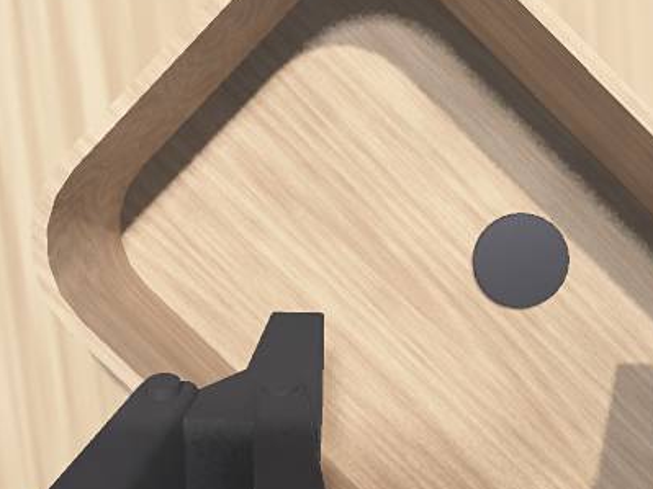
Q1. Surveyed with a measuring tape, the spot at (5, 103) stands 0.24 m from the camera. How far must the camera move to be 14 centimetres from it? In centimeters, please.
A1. 10 centimetres.

